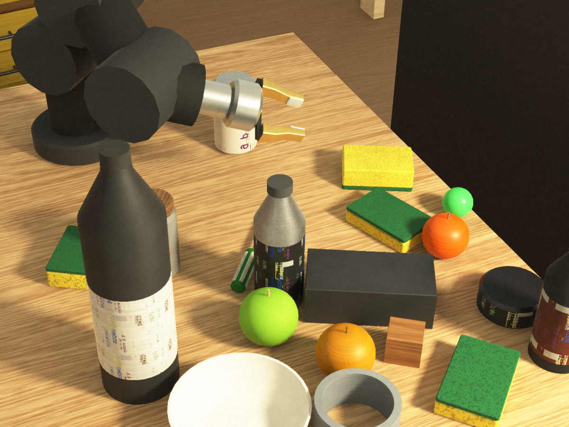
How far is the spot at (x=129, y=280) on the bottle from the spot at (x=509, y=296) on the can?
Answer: ~47.5 centimeters
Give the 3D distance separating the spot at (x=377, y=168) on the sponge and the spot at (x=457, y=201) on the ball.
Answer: ~13.1 centimeters
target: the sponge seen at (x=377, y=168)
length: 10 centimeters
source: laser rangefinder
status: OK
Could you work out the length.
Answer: 10 centimeters
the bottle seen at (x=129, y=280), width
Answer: ~8.2 centimeters
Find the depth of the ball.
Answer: ~123.1 centimeters
